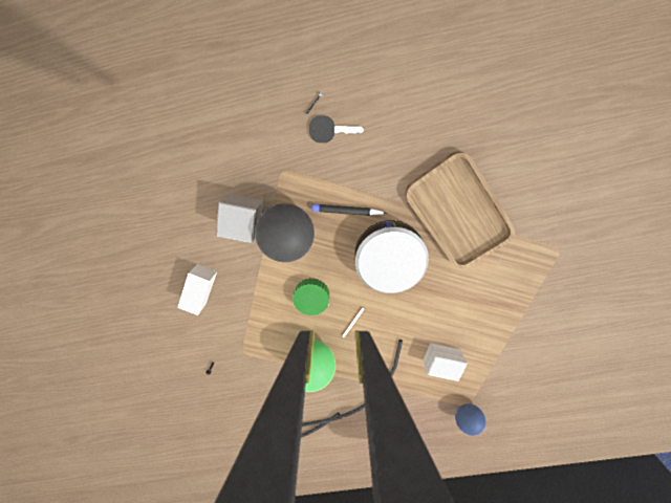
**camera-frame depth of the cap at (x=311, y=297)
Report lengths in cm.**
44.1

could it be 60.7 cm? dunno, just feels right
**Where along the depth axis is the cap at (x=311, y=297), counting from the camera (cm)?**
44.1

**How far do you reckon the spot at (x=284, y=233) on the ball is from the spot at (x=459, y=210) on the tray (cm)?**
20.6

